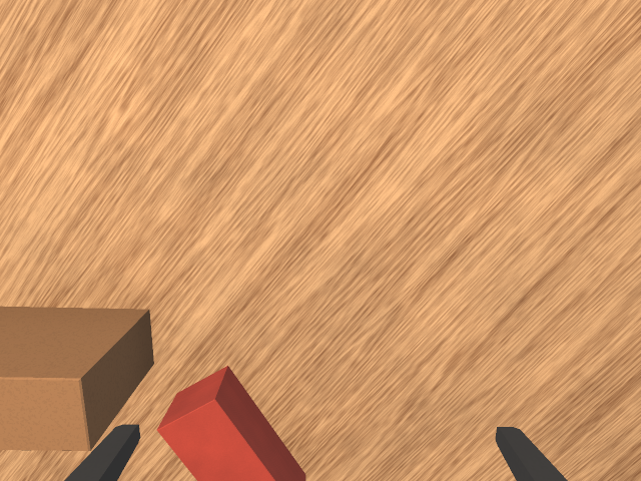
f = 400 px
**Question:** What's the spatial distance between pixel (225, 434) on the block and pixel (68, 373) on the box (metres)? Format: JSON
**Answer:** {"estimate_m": 0.105}

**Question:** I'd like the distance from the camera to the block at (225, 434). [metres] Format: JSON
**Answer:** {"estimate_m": 0.257}

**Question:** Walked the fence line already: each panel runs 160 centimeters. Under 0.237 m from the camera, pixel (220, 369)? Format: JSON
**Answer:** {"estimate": false}

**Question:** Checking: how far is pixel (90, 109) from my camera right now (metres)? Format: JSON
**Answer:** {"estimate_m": 0.246}

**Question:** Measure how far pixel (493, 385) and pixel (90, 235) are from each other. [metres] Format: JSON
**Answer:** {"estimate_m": 0.307}

